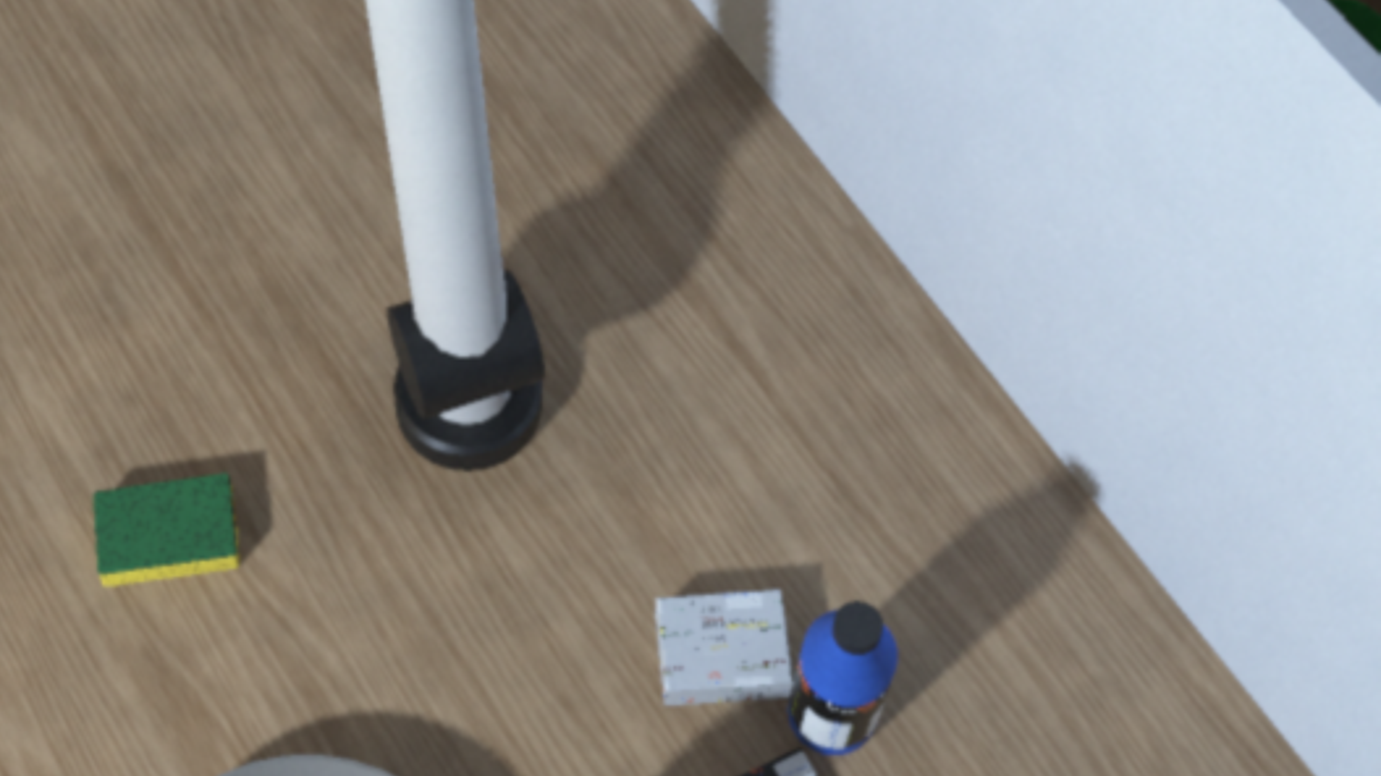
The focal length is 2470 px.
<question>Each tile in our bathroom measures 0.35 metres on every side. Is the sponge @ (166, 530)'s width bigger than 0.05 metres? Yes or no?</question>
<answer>yes</answer>
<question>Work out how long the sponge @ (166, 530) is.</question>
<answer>0.09 metres</answer>
